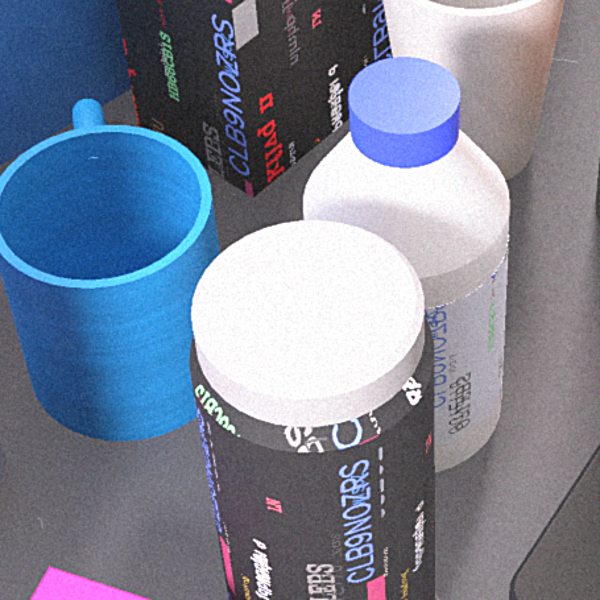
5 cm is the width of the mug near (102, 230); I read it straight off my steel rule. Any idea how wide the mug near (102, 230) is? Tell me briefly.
No need to estimate: it's 5 cm.
